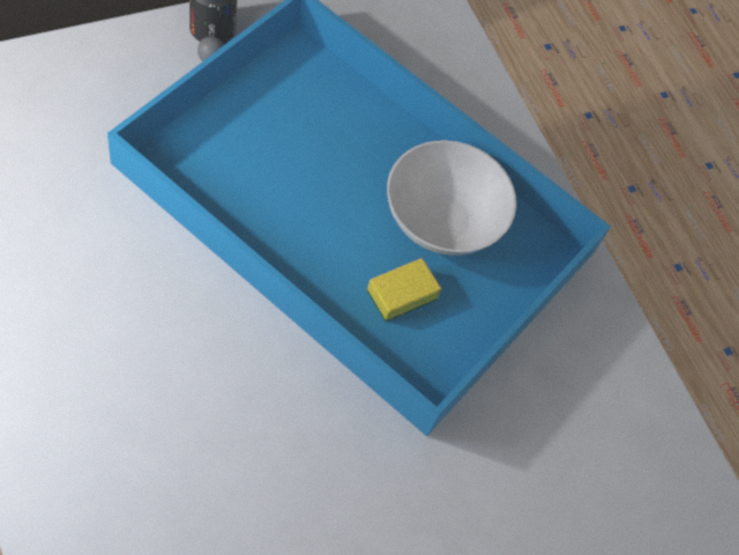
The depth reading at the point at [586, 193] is 2.47 m.
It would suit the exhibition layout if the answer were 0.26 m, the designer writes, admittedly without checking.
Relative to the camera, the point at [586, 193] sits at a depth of 2.47 m.
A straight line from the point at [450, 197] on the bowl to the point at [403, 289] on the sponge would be 0.2 m long.
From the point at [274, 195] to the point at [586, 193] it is 1.07 m.
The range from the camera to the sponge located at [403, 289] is 1.52 m.
